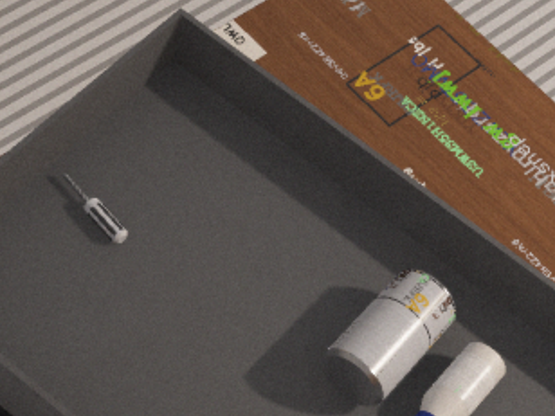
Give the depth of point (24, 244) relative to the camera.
1.6 meters
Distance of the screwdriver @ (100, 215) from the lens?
1.61 meters
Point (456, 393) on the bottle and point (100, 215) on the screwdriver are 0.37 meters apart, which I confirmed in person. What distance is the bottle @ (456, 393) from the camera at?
1.55 meters
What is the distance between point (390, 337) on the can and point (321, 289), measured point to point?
0.12 meters
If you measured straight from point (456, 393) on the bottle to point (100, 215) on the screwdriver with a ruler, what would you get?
0.37 meters
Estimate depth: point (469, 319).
1.65 meters
